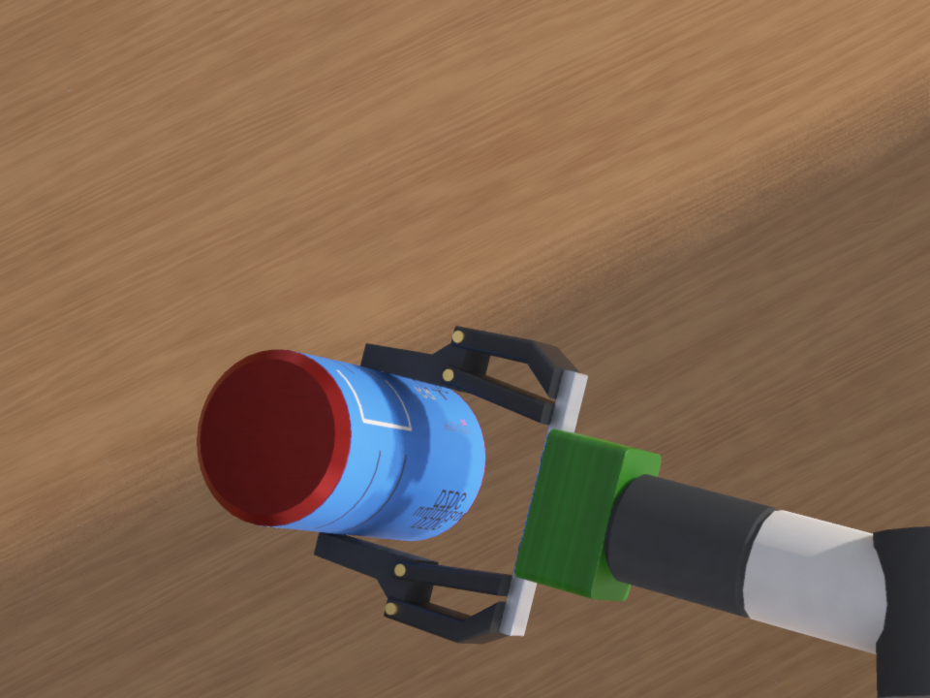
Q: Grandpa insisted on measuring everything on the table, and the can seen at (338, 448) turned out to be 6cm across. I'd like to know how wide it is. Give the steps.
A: Physical size = 6.0 cm (as stated)
Answer: 6.0 cm
